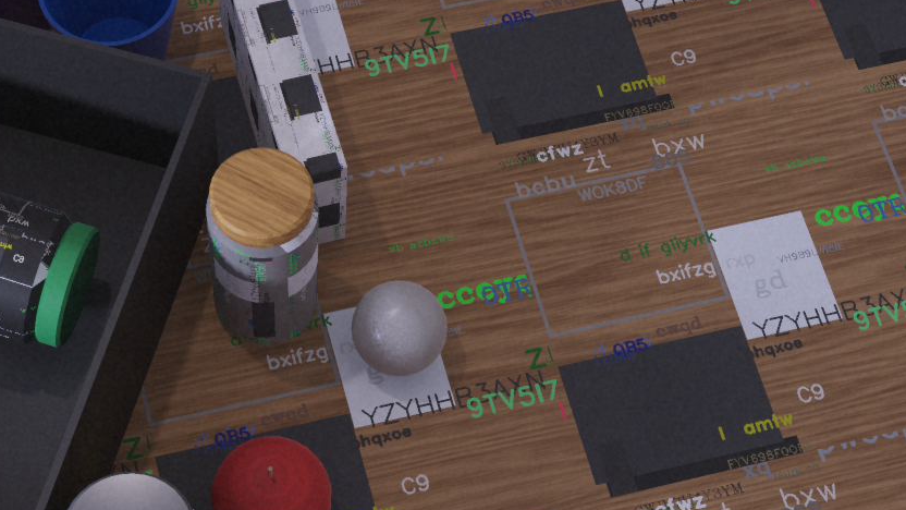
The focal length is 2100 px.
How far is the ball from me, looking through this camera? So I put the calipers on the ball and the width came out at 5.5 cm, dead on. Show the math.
Physical span: about 5.5 cm (given)
Edge pixels: (352, 328), (447, 328)
Span in the image = 447 - 352 = 95 px
Depth = focal length * physical span / span in the image = 2100 * 5.5 / 95 = 121.6 cm
